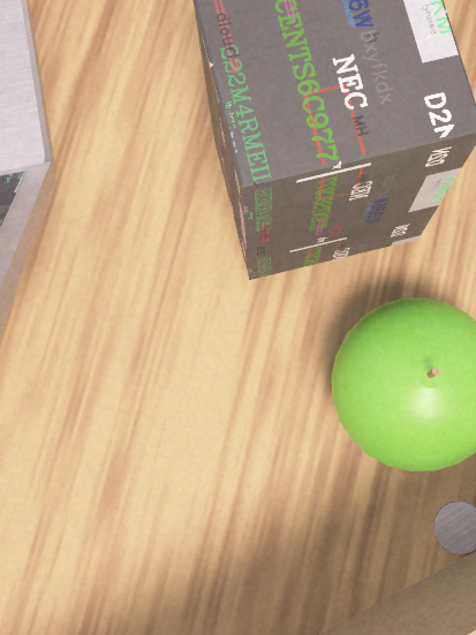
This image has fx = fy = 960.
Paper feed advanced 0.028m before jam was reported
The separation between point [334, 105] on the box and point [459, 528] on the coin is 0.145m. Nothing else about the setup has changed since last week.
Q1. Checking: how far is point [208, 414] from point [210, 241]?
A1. 0.056m.

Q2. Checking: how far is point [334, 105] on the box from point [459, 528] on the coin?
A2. 0.145m.

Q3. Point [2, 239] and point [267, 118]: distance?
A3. 0.076m.

